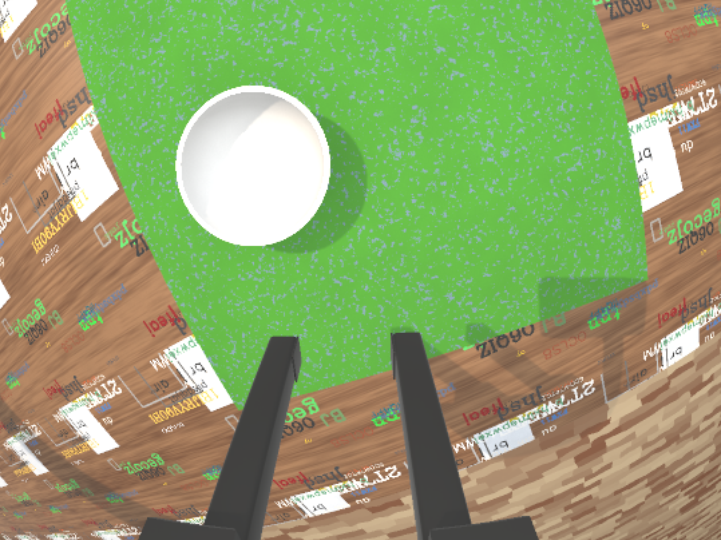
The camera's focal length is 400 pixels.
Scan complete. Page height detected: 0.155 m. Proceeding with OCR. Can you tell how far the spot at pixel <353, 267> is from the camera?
The spot at pixel <353, 267> sits 0.241 m from the camera.
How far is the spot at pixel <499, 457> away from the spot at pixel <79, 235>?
Measured point to point, the spot at pixel <499, 457> and the spot at pixel <79, 235> are 1.382 m apart.
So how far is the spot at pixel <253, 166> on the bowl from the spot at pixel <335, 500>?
A string stretched from the spot at pixel <253, 166> on the bowl to the spot at pixel <335, 500> would measure 0.286 m.
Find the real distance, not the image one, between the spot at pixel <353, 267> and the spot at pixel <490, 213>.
The distance from the spot at pixel <353, 267> to the spot at pixel <490, 213> is 0.089 m.
